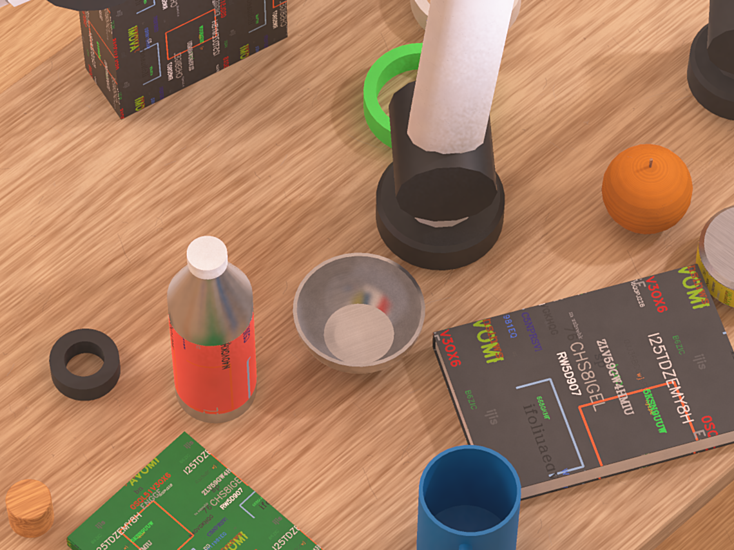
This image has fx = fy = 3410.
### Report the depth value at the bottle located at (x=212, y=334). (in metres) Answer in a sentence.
The camera depth at the bottle located at (x=212, y=334) is 2.57 m.

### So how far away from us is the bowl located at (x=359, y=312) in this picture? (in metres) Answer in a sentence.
The camera depth at the bowl located at (x=359, y=312) is 2.74 m.

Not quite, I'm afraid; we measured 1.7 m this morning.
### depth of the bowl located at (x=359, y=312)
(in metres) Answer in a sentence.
In camera coordinates, the bowl located at (x=359, y=312) has a depth of 1.7 m.

